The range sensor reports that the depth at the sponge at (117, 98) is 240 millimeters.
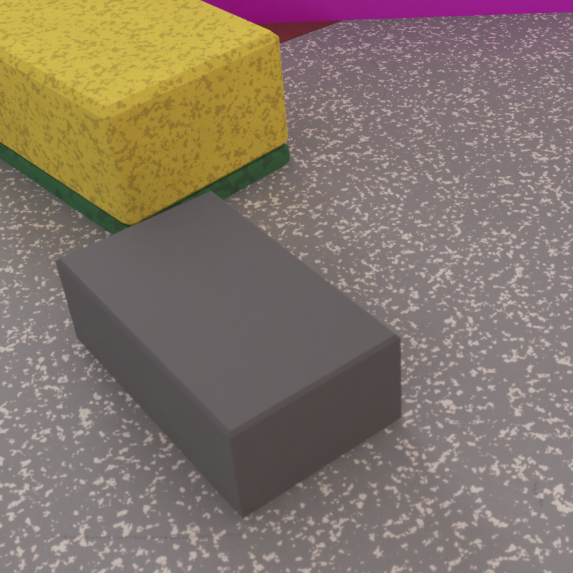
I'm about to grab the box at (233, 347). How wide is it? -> About 45 millimeters.
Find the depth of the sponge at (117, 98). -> 240 millimeters.
